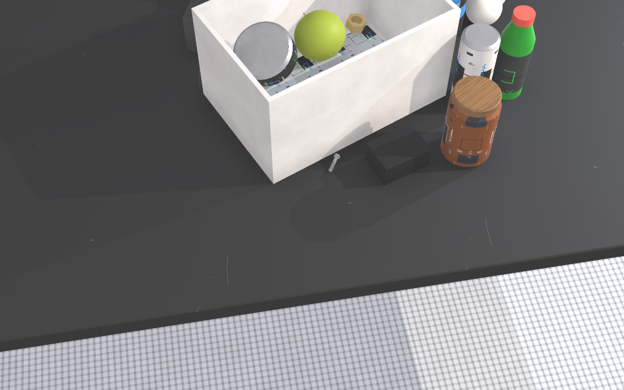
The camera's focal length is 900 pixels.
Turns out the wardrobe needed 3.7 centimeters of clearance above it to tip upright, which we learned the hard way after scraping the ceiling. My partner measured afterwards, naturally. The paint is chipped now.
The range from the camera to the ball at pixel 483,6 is 138.1 centimeters.
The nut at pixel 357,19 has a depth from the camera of 131.3 centimeters.
